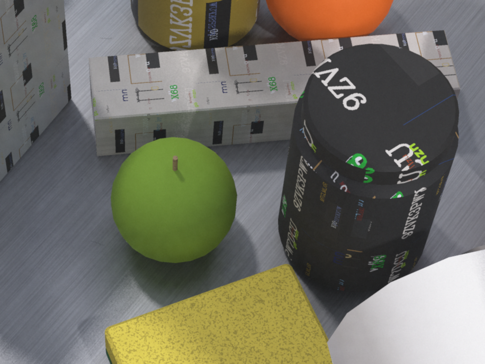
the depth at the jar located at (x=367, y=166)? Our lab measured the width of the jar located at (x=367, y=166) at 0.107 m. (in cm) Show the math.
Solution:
Actual size = 10.7 cm (as stated)
Edge pixels: (290, 142), (442, 192)
Size in pixels = sqrt((442 - 290)^2 + (192 - 142)^2) = 160 px
Focal length: about 1420 px
Distance = focal length * actual size / size in pixels = 1420 * 10.7 / 160 = 95.0 cm
